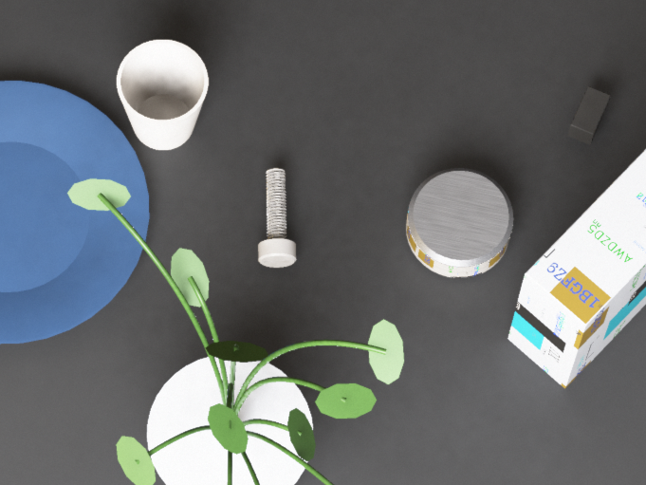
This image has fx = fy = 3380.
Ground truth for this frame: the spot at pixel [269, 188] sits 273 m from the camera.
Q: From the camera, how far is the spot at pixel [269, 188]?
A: About 273 centimetres, going by the photo. Is 273 m a typo?
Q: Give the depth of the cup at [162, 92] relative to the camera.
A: 277 centimetres
